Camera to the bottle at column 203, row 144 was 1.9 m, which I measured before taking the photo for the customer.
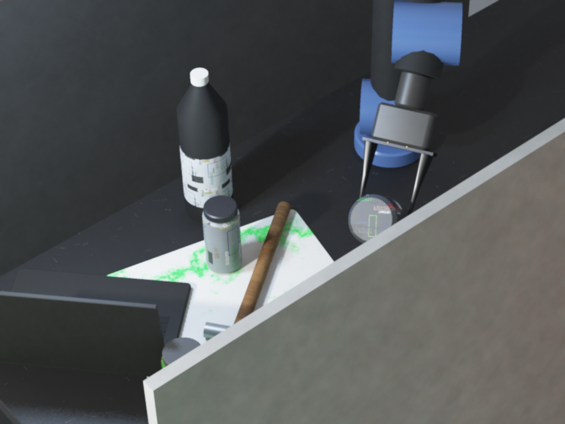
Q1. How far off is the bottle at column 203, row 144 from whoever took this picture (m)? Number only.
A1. 1.9

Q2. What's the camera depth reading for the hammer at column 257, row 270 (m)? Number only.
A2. 1.9

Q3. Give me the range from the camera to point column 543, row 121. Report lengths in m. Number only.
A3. 2.14

